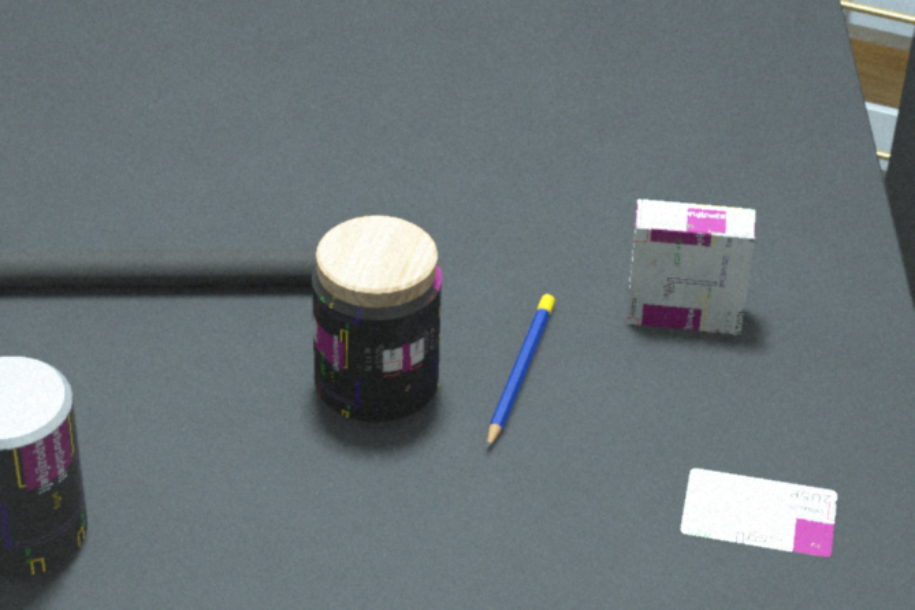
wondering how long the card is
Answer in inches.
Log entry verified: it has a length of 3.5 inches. 3.5 inches
